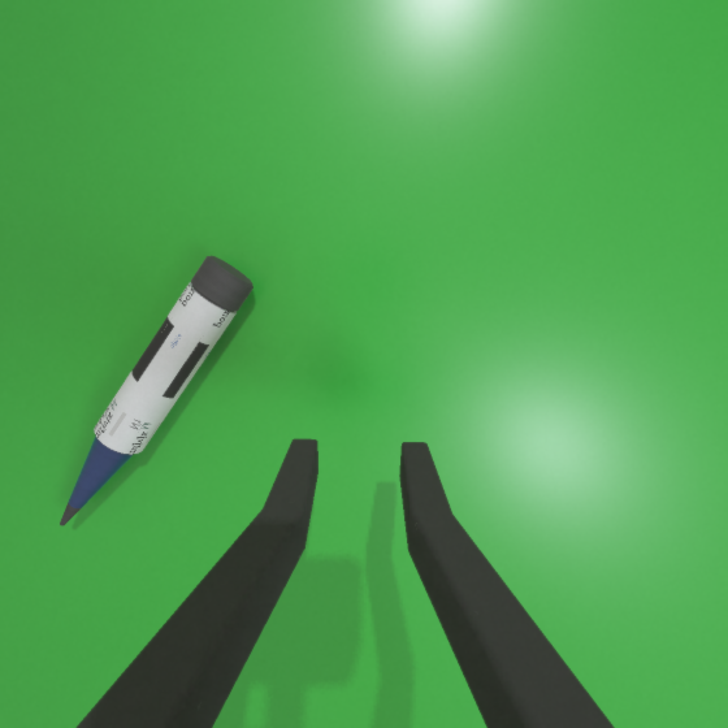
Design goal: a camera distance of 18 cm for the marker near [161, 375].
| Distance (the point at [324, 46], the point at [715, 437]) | 19 cm. |
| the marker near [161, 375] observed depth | 15 cm. |
